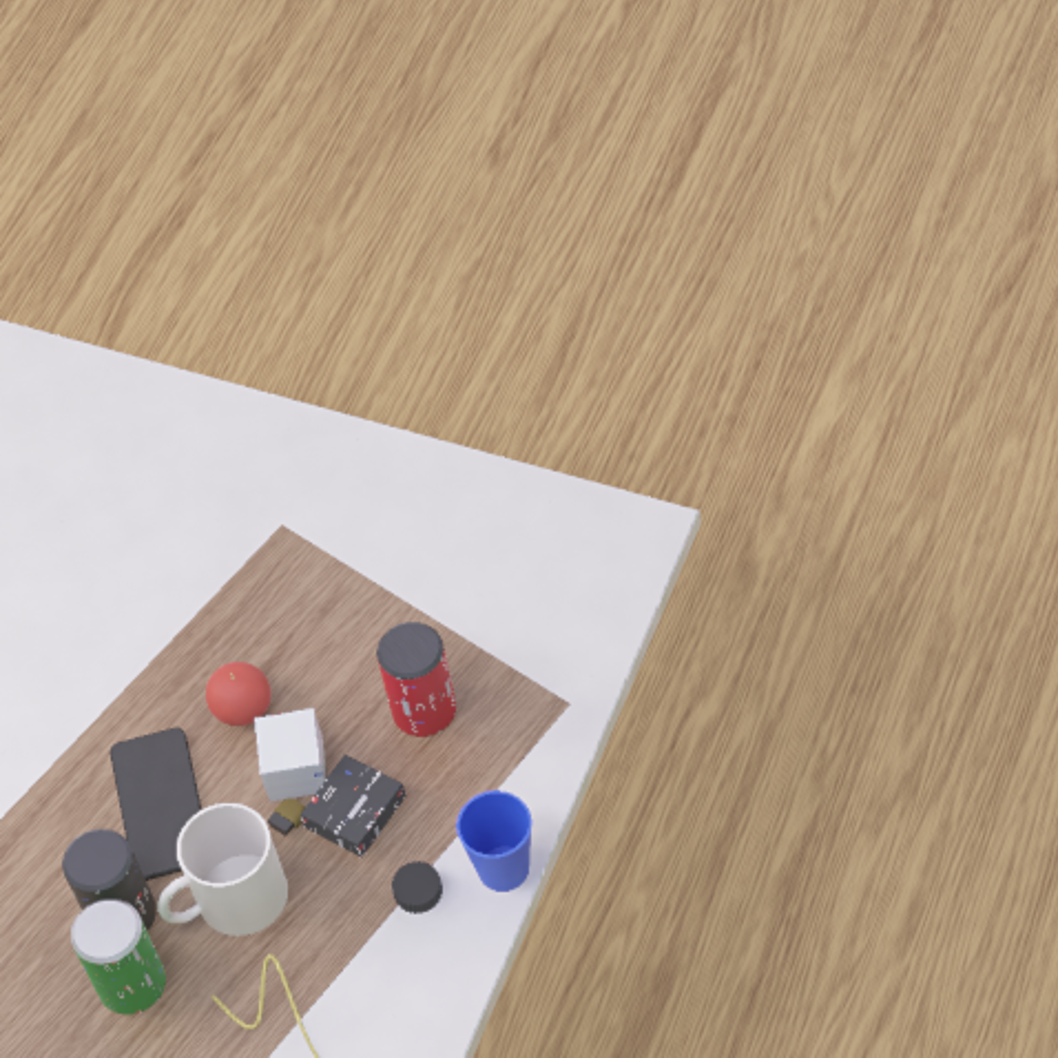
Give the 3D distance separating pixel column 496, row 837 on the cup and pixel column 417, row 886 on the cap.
Around 0.09 m, point to point.

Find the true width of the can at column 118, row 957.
About 0.06 m.

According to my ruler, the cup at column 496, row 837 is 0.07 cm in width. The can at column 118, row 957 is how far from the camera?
Estimated at 2.57 m.

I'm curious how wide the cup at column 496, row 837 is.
Roughly 0.07 m. The 0.07 cm figure must have the wrong number or unit.

